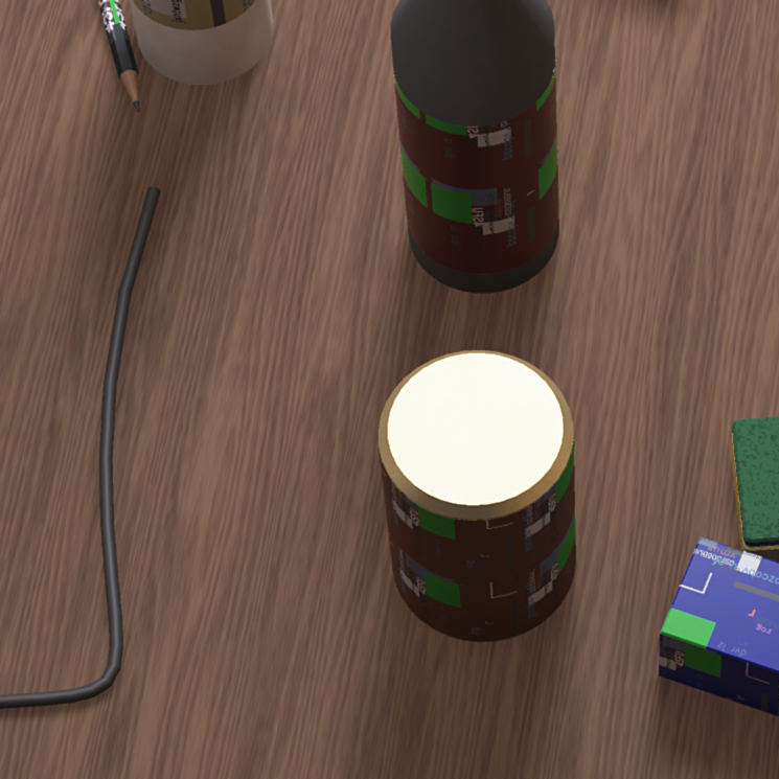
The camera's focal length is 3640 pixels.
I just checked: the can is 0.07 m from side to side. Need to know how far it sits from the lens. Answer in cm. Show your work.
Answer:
Real span = 7.0 cm, as given
Opposite edges: (385, 498), (574, 493)
Span in pixels = √((574 − 385)² + (498 − 493)²) = 189 px
Distance from the camera = focal length × real span ÷ span in pixels = 3640 × 7.0 ÷ 189 = 134.8 cm
